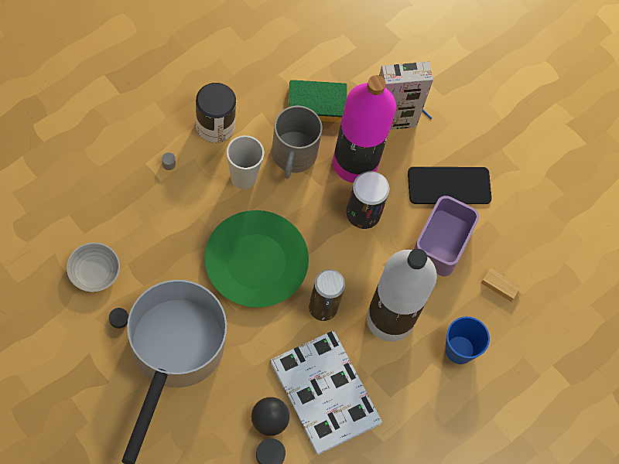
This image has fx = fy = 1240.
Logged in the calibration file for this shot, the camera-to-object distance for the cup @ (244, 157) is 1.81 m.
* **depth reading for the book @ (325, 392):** 1.7 m.
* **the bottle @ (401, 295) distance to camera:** 1.58 m.
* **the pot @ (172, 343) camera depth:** 1.72 m.
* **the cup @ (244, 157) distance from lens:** 1.81 m.
